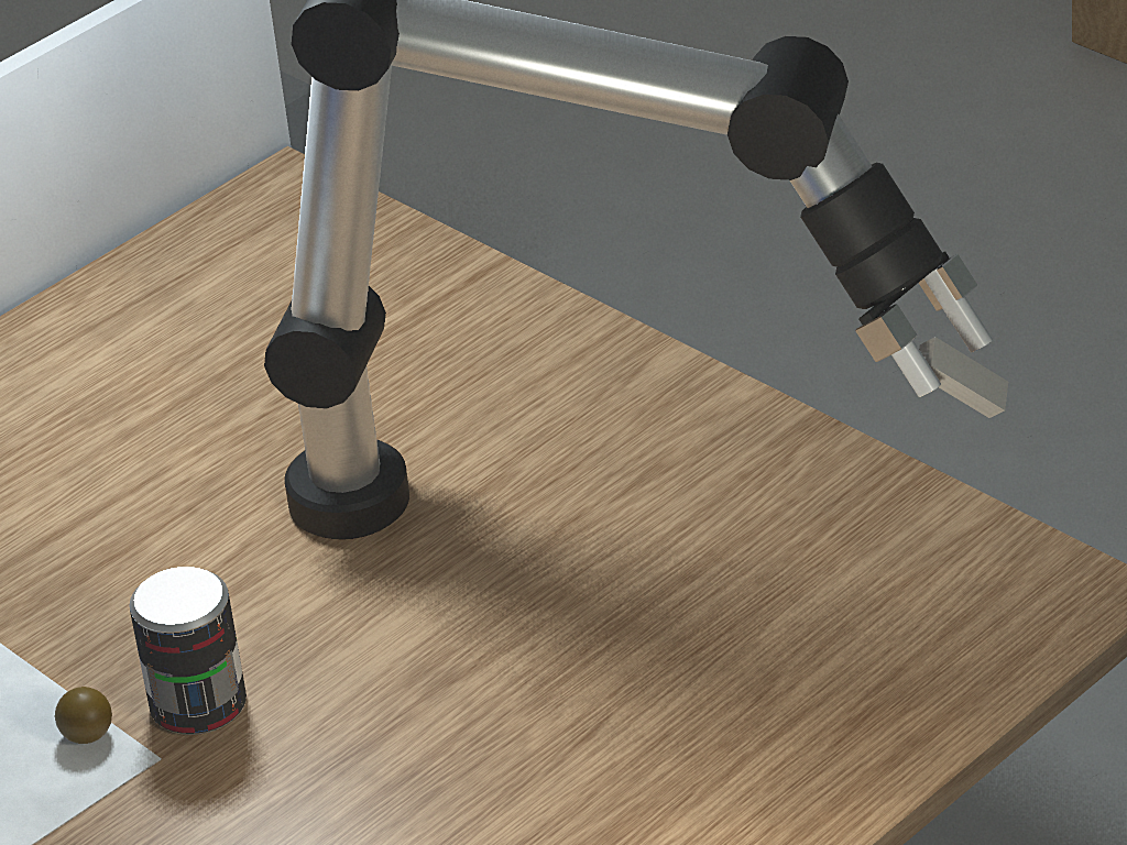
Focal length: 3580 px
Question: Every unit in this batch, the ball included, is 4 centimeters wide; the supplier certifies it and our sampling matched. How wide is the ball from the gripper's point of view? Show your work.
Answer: Real size = 4.0 cm (as stated)
No estimate is needed, so the answer is 4.0 cm.
